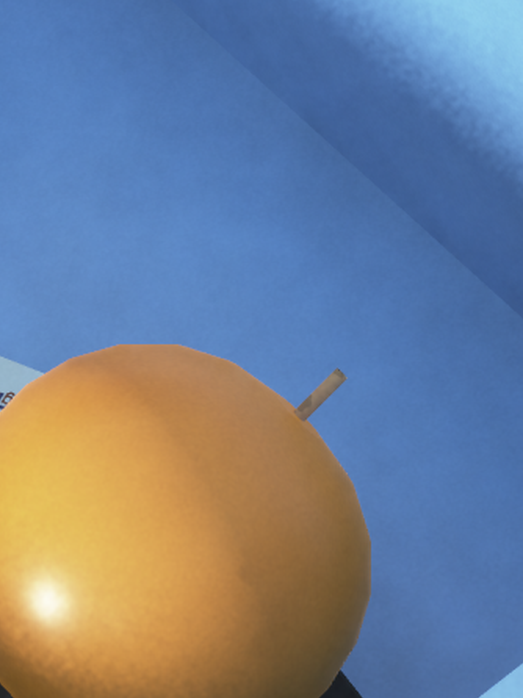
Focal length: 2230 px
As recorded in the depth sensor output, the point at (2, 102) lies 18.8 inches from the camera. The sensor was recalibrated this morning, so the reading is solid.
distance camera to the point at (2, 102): 18.8 inches
